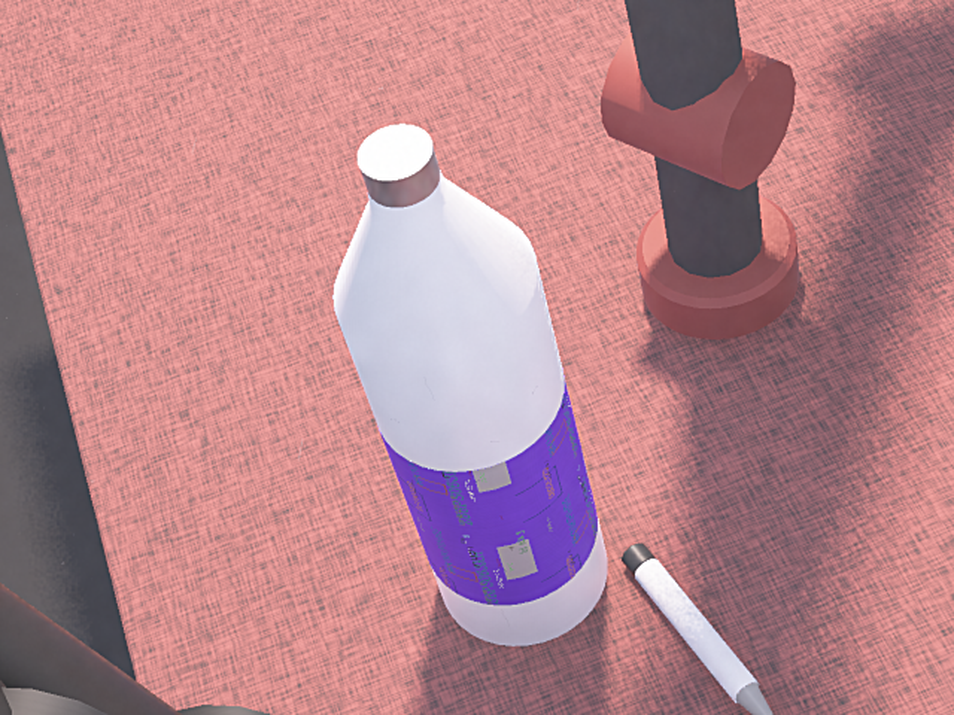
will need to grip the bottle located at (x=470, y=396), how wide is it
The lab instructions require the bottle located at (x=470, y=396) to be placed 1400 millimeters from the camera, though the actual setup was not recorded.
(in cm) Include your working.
Depth ≈ 81.4 cm
Edges: (374, 414), (558, 353)
Span in pixels = √((558 - 374)² + (414 - 353)²) = 194 px
Focal length ≈ 1870 px
Real span = depth × span in pixels / focal length = 81.4 × 194 / 1870 = 8.4 cm
